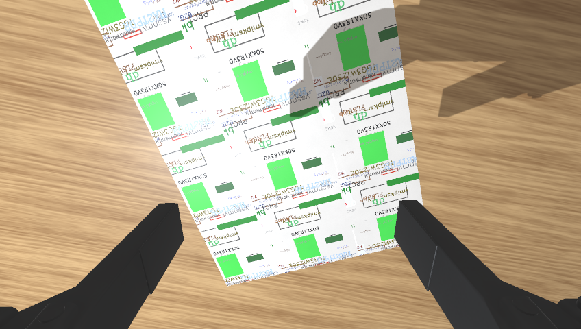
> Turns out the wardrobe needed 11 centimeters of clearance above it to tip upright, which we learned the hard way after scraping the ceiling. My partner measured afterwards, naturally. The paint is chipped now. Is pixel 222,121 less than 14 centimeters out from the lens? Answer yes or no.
No
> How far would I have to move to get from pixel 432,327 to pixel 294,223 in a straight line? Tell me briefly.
I'd say 21 centimeters.
